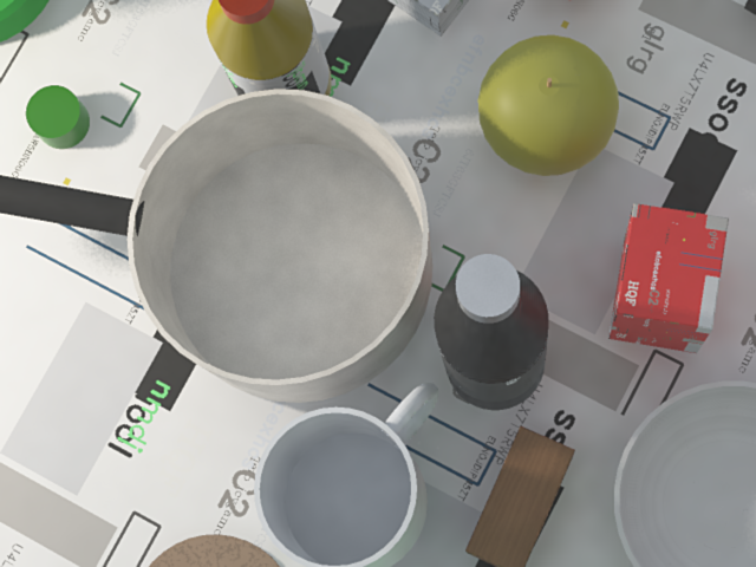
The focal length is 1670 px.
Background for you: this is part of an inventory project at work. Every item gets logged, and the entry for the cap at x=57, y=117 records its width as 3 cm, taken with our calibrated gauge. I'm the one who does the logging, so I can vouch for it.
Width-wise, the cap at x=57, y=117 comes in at 3 cm.
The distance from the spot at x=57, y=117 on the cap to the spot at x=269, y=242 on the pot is 12 cm.
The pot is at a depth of 78 cm.
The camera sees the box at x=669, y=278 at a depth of 70 cm.
